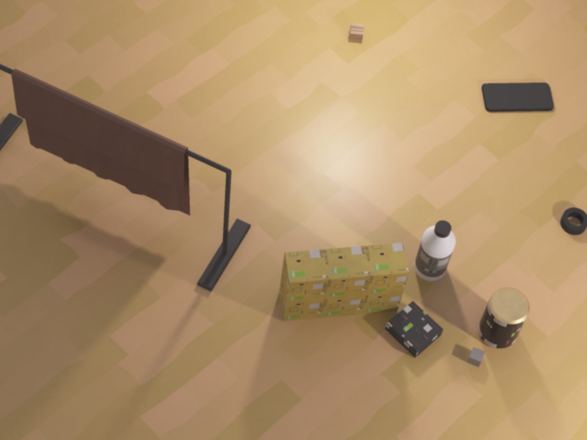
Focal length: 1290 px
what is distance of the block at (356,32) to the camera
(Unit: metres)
2.71 m
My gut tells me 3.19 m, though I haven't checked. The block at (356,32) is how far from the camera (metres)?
2.71 m
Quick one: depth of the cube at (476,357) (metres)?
2.34 m
